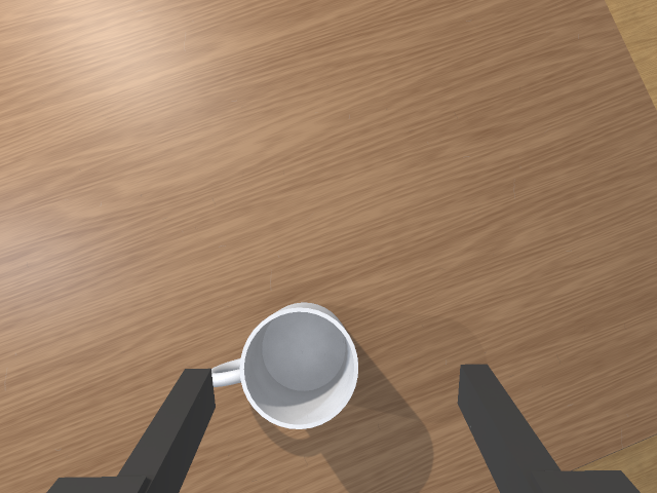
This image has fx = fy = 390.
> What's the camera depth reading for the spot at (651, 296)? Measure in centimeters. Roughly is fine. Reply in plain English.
Seen from the camera, the spot at (651, 296) lies at a depth of 38cm.
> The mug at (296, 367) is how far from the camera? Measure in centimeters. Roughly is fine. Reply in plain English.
The mug at (296, 367) is at a depth of 36cm.
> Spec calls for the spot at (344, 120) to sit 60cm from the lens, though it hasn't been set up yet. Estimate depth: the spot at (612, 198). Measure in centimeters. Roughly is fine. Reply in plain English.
Seen from the camera, the spot at (612, 198) lies at a depth of 39cm.
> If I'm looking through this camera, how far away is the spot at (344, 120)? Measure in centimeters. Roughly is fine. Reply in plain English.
Seen from the camera, the spot at (344, 120) lies at a depth of 39cm.
